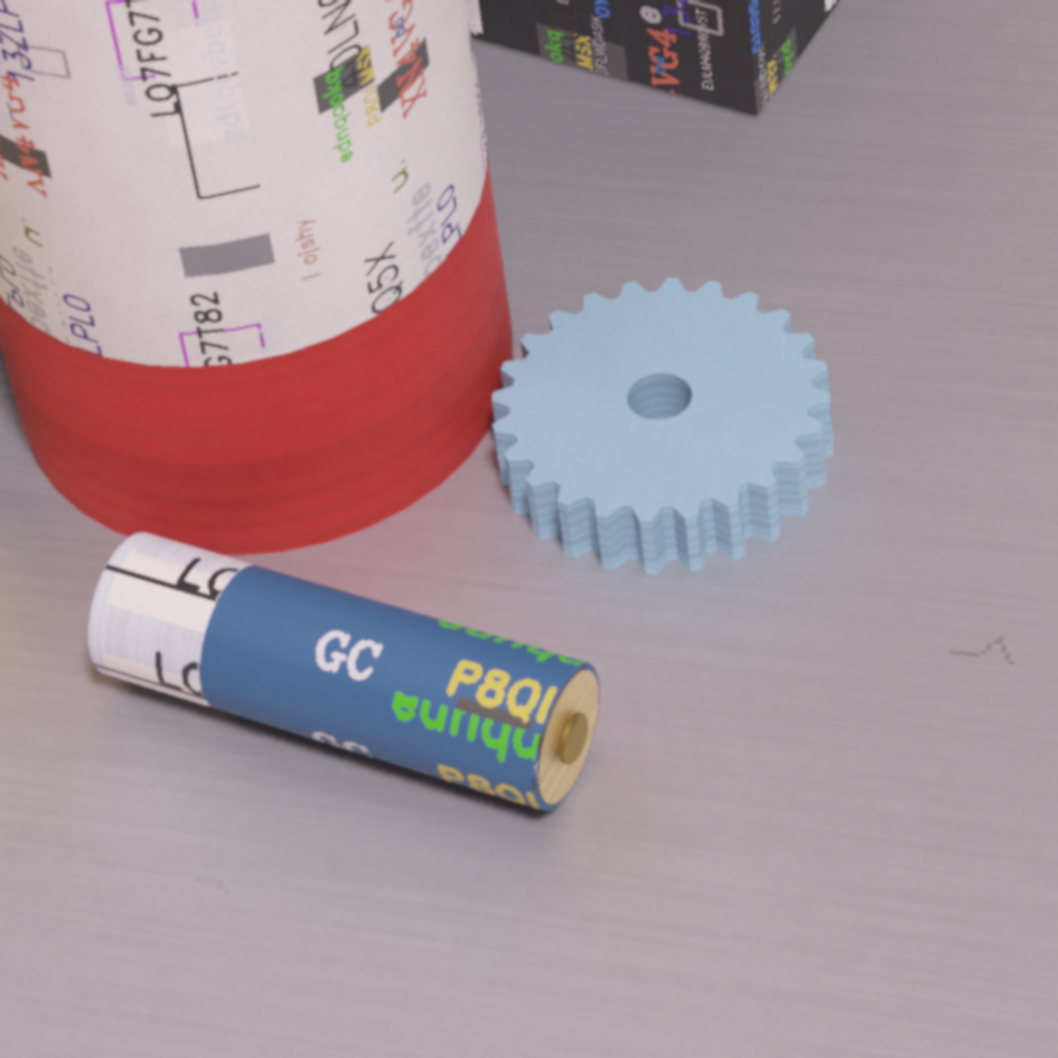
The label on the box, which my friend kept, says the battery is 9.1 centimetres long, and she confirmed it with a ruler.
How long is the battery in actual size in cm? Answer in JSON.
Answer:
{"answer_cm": 9.1}
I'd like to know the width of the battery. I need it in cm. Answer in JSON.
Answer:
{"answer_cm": 2.6}
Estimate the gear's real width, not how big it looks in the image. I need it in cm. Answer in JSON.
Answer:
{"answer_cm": 6}
